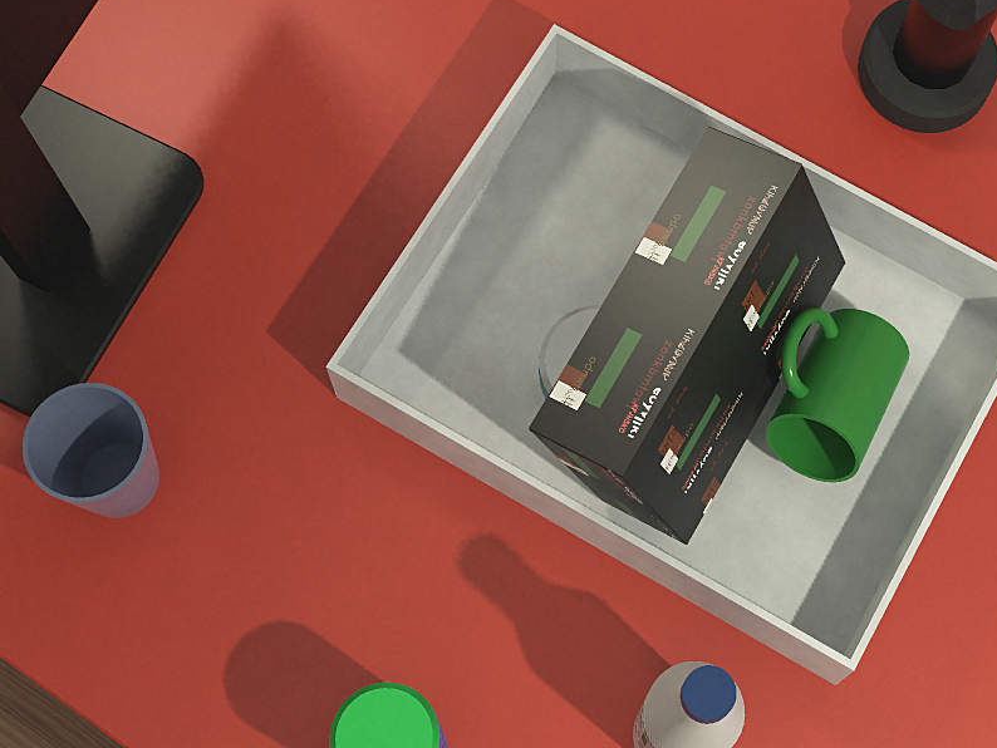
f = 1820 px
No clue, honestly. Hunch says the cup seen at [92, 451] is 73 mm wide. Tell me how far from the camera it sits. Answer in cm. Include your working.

True size ≈ 8.9 cm
Endpoints: (29, 421), (158, 471)
Size in the image = √((158 − 29)² + (471 − 421)²) = 138 px
Depth = focal length × true size / size in the image = 1820 × 8.9 / 138 = 117.4 cm
